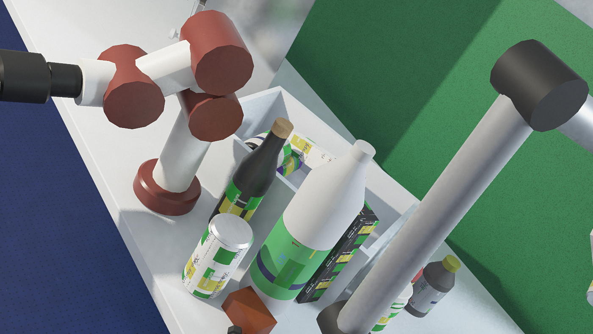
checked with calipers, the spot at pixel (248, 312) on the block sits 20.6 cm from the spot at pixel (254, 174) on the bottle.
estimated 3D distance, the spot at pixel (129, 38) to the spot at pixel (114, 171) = 46.5 cm
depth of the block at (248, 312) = 82.6 cm
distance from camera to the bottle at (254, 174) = 88.9 cm
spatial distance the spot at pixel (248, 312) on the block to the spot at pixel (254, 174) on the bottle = 20.6 cm
